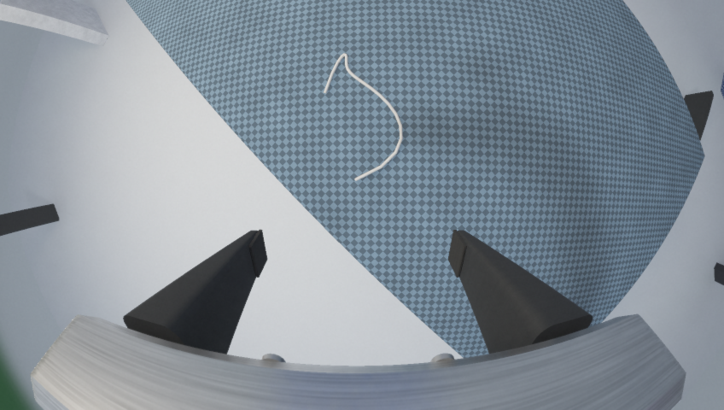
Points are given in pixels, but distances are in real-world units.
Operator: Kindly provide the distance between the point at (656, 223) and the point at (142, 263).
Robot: Around 2171 mm
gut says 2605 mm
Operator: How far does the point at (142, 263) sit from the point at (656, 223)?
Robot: Around 2171 mm
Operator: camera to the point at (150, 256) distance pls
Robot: Around 1215 mm
